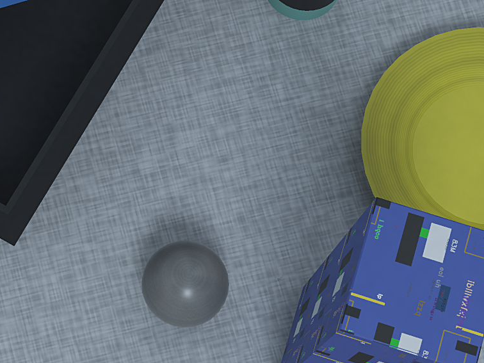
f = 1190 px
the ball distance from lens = 74.7 cm
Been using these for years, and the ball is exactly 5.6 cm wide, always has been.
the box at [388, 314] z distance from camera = 59.7 cm
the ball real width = 5.6 cm
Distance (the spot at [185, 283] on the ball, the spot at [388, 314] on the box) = 18 cm
